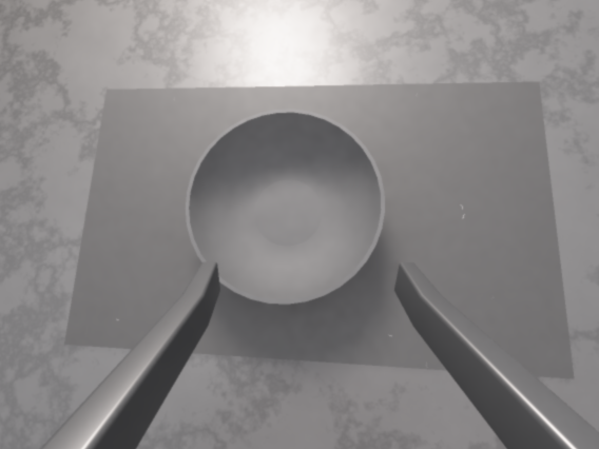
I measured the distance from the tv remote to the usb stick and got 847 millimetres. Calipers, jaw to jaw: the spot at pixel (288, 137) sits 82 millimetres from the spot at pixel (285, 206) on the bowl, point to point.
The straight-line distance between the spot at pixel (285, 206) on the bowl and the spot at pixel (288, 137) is 82 millimetres.
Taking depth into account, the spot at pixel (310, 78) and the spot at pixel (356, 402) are 402 millimetres apart.
